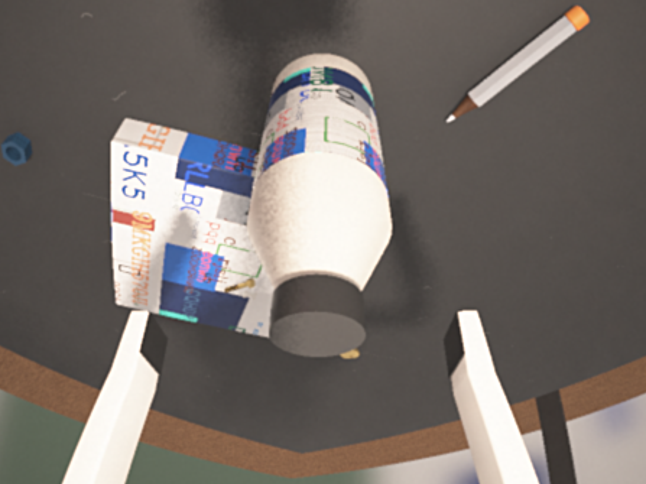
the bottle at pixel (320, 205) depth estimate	133 mm.
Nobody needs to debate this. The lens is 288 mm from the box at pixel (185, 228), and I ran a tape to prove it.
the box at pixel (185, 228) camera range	288 mm.
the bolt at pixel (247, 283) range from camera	329 mm.
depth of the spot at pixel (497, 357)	515 mm.
